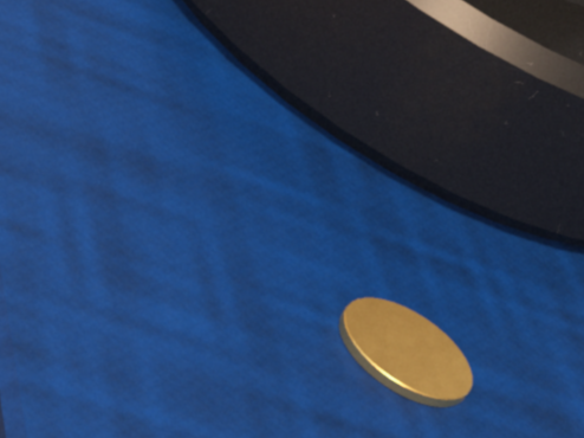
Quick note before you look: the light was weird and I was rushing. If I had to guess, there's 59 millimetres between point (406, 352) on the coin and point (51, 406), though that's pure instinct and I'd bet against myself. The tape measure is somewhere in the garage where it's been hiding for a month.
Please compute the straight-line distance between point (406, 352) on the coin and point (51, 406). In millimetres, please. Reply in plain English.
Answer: Just about 78 millimetres.
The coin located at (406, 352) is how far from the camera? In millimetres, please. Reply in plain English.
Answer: Estimated at 409 millimetres.
